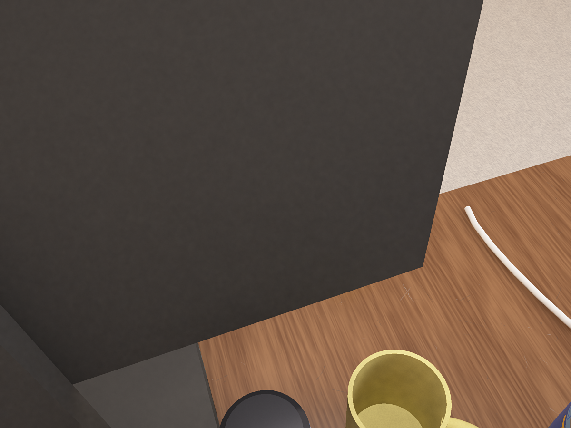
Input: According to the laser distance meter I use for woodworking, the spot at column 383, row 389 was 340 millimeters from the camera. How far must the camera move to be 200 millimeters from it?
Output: That would be 140 millimeters.
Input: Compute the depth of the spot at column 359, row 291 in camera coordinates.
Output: 417 millimeters.
